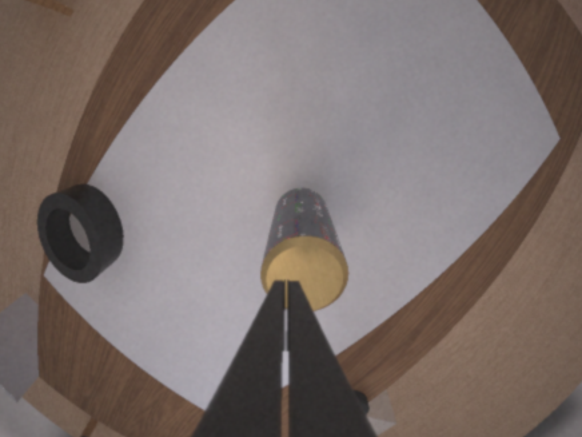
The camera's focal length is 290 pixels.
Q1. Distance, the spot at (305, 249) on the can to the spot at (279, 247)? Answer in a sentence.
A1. Measured point to point, the spot at (305, 249) on the can and the spot at (279, 247) are 0.014 m apart.

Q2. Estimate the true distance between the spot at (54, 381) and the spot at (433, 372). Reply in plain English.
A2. Straight-line distance, the spot at (54, 381) to the spot at (433, 372): 1.912 m.

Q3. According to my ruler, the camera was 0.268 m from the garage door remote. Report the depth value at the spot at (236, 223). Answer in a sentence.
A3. Measured from the camera, the spot at (236, 223) is 0.298 m away.

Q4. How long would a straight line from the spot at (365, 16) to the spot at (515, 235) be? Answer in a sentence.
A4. The vector from the spot at (365, 16) to the spot at (515, 235) has a length of 0.327 m.

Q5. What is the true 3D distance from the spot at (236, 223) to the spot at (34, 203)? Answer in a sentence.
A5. Measured point to point, the spot at (236, 223) and the spot at (34, 203) are 1.711 m apart.

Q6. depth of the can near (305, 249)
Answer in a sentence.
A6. The can near (305, 249) is at a depth of 0.159 m.

